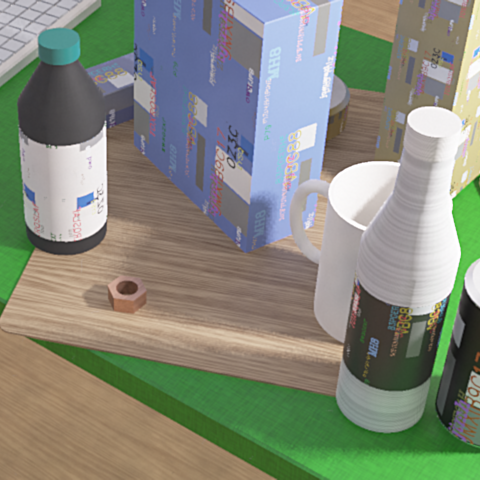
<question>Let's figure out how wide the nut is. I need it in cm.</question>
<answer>about 2.8 cm</answer>
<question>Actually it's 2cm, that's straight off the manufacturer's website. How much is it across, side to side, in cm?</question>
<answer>2 cm</answer>
